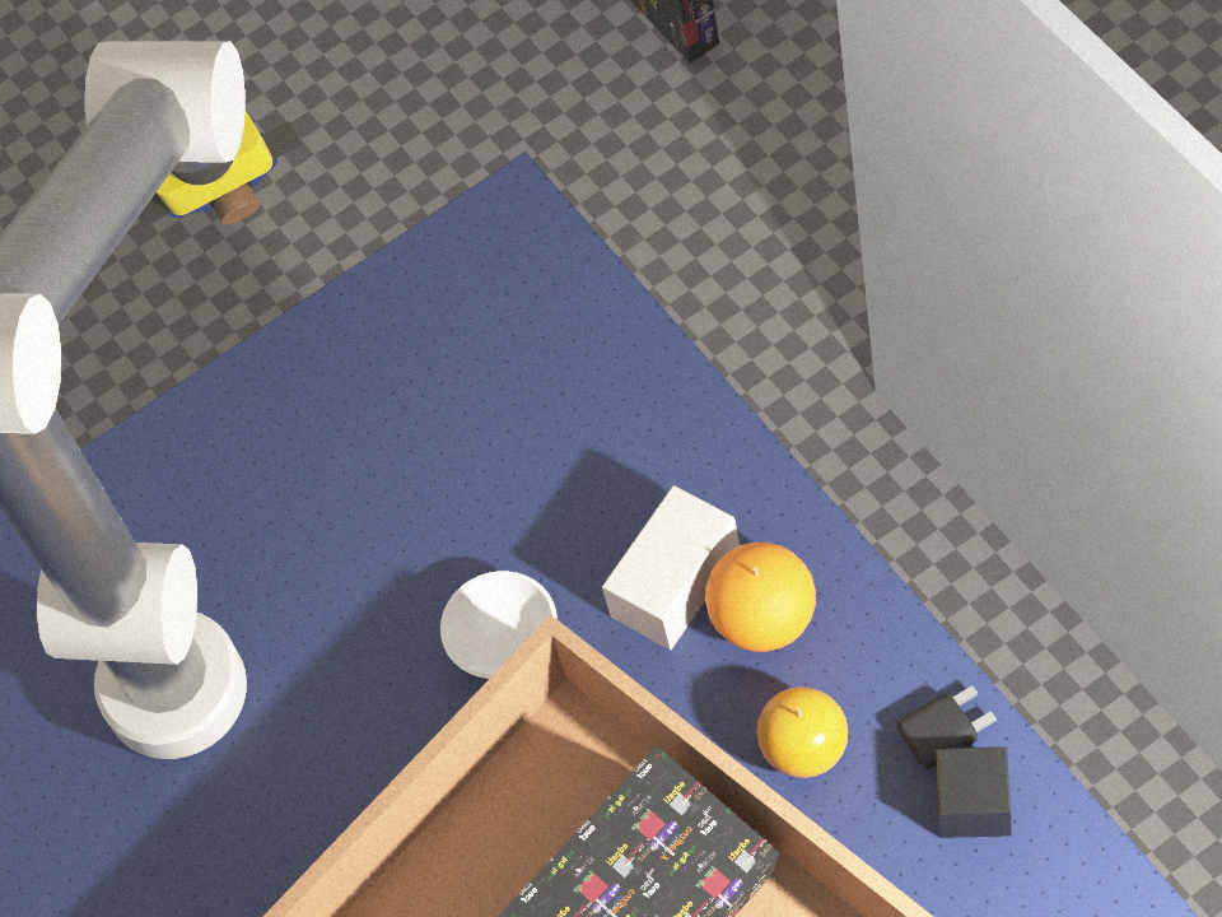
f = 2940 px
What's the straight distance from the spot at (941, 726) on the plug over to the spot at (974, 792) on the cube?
approx. 0.07 meters

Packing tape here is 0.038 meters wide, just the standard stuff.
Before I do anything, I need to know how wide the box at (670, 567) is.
approx. 0.06 meters

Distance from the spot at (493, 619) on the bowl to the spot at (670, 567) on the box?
approx. 0.14 meters

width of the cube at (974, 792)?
approx. 0.04 meters

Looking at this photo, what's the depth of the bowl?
approx. 2.05 meters

